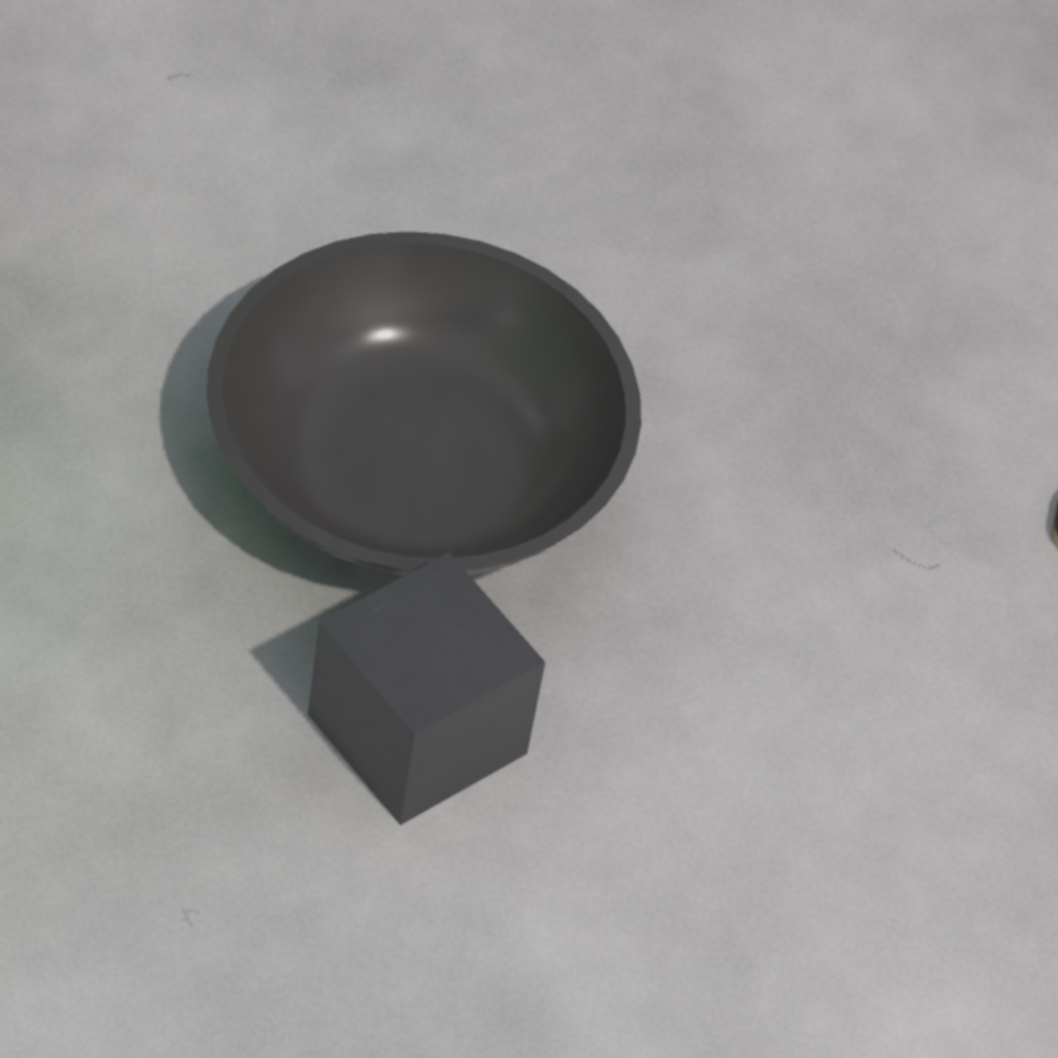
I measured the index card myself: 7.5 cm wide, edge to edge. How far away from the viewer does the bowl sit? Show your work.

Real size ~ 8.2 cm
Edge pixels: (208, 407), (639, 398)
Apparent size = sqrt((639 - 208)**2 + (407 - 398)**2) = 431 px
Focal length ~ 4310 px
Distance = focal length * real size / apparent size = 4310 * 8.2 / 431 = 82.0 cm
